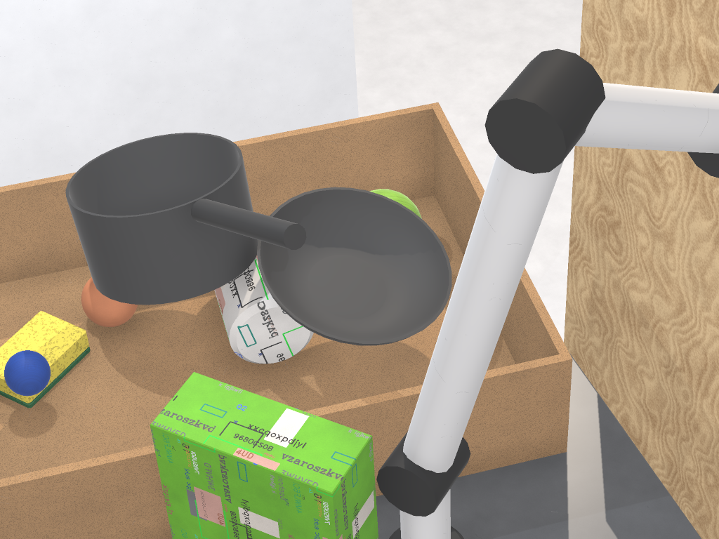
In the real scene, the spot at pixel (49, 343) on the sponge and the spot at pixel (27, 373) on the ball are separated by 8 centimeters, point to point.
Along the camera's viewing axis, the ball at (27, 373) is 145 centimeters out.
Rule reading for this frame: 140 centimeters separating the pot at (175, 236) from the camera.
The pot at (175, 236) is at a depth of 140 centimeters.
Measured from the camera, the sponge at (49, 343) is 151 centimeters away.
